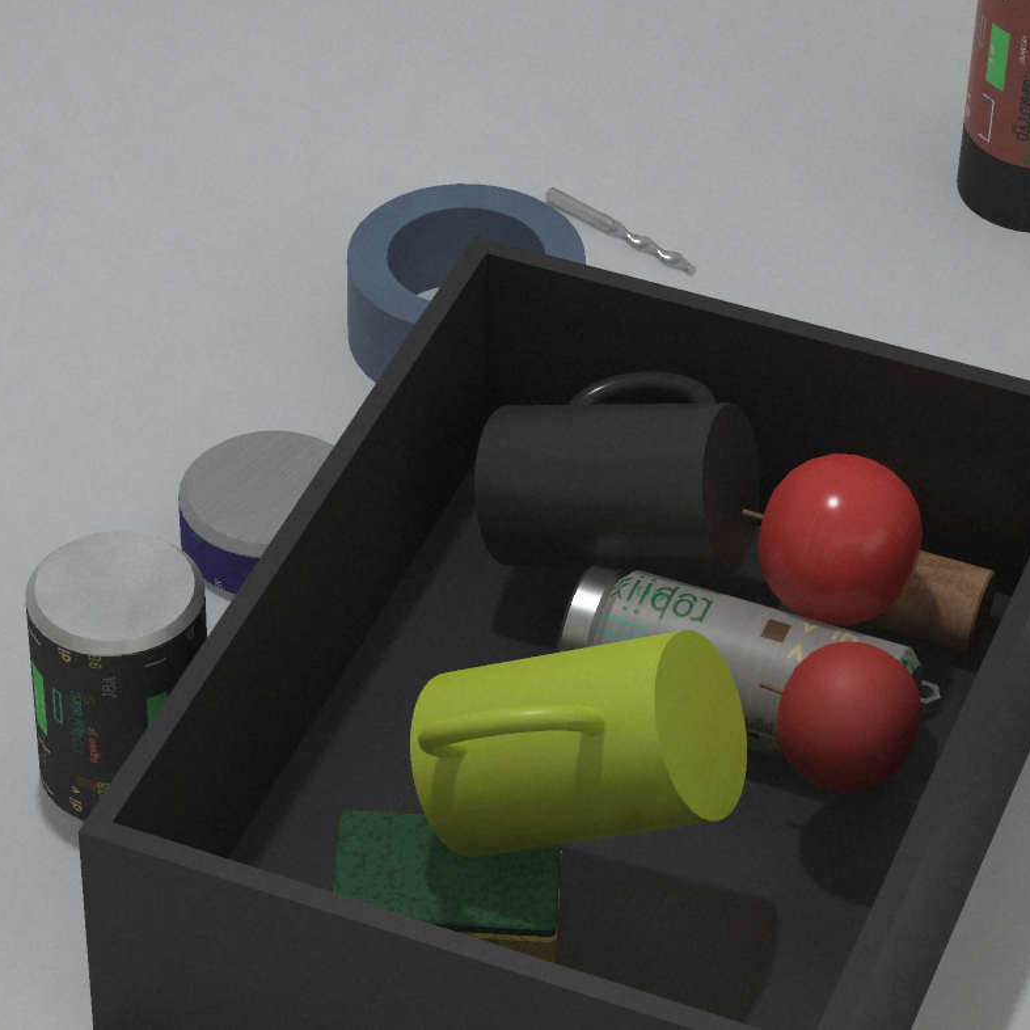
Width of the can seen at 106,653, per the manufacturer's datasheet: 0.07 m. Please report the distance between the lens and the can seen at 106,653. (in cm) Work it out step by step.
Physical size = 7.0 cm (as stated)
Edge pixels: (26, 616), (160, 706)
Apparent size = √((160 - 26)² + (706 - 616)²) = 161 px
Focal length ≈ 3970 px
Distance = focal length · physical size / apparent size = 3970 · 7.0 / 161 = 172.6 cm
